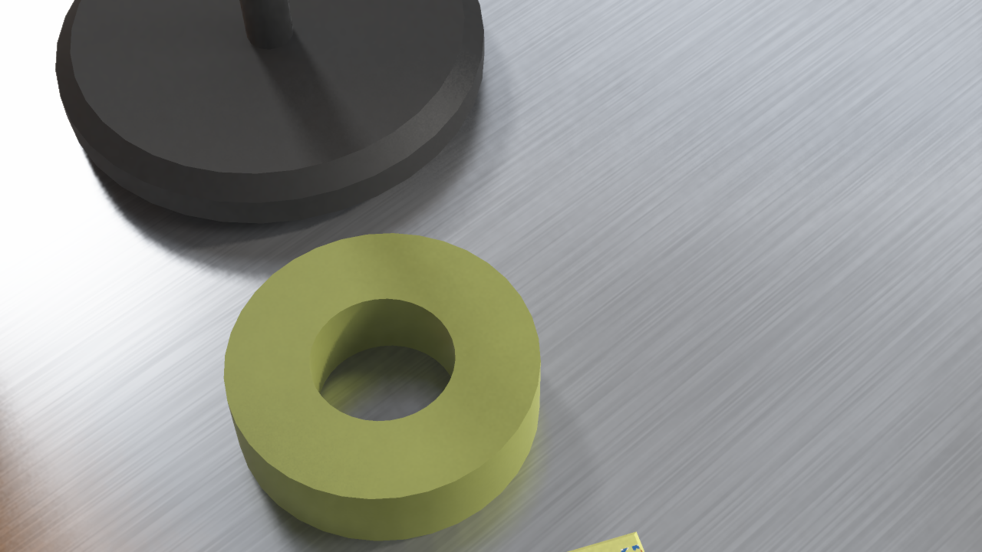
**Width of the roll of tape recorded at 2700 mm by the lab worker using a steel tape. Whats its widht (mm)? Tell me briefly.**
That 2700 mm doesn't fit this picture. I'd estimate 68 mm.

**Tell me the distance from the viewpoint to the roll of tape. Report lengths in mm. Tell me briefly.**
I'd say 330 mm.

